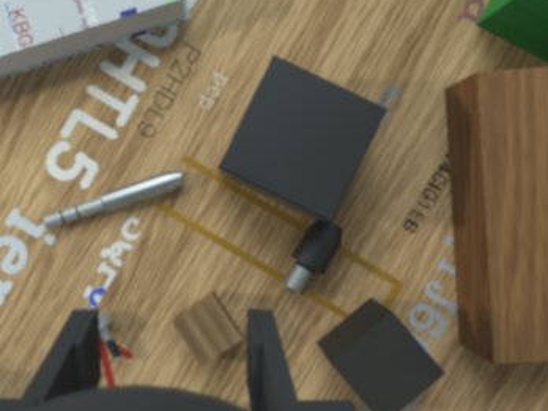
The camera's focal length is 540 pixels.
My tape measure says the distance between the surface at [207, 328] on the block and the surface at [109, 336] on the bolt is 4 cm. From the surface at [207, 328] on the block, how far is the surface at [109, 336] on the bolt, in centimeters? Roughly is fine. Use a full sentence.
From the surface at [207, 328] on the block to the surface at [109, 336] on the bolt it is 4 cm.
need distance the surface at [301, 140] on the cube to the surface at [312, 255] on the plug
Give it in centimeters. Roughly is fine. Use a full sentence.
From the surface at [301, 140] on the cube to the surface at [312, 255] on the plug it is 5 cm.
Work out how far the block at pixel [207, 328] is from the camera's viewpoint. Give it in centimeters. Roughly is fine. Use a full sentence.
Seen from the camera, the block at pixel [207, 328] lies at a depth of 20 cm.
